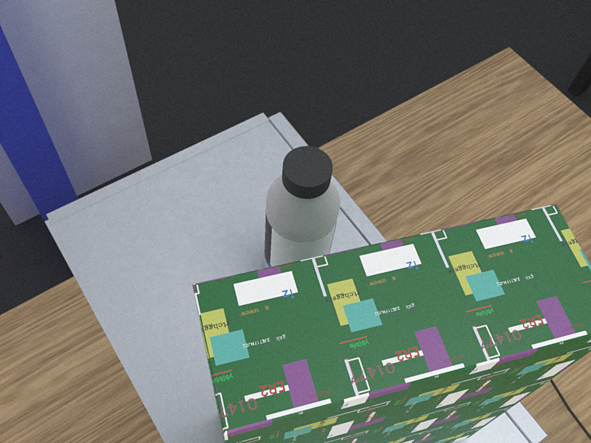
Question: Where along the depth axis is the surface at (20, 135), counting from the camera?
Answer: ~1287 millimetres

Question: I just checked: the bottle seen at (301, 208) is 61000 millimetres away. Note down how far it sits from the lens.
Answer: 61000 millimetres can't be right. It looks like about 380 millimetres.

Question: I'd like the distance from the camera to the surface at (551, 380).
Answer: ~1023 millimetres

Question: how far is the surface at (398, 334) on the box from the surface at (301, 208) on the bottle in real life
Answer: ~159 millimetres

